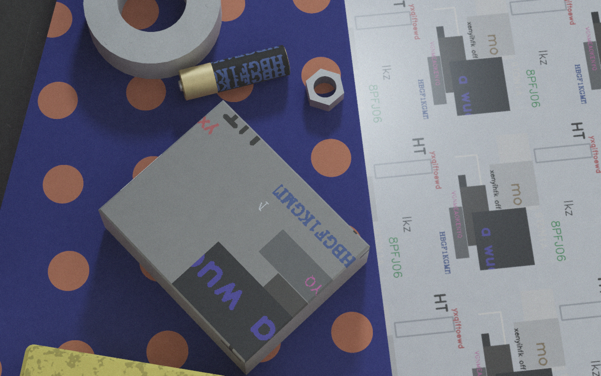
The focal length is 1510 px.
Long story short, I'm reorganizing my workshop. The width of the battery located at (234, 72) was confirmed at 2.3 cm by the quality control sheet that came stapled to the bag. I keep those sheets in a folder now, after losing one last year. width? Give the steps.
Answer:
Physical size ≈ 2.3 cm, as given
So the width is 2.3 cm.
